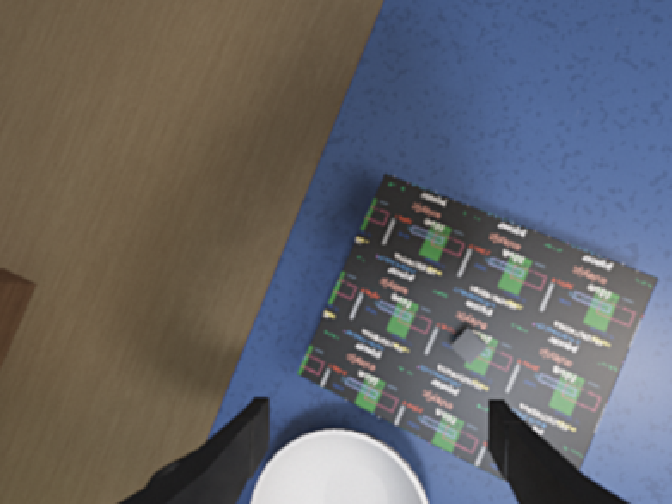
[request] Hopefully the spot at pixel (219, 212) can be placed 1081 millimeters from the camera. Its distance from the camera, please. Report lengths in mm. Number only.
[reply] 1254
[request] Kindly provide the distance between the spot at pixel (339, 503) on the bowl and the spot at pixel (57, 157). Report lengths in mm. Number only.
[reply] 1382
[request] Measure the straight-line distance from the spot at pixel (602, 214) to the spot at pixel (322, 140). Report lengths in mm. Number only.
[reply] 875
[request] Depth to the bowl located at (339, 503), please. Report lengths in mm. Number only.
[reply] 443
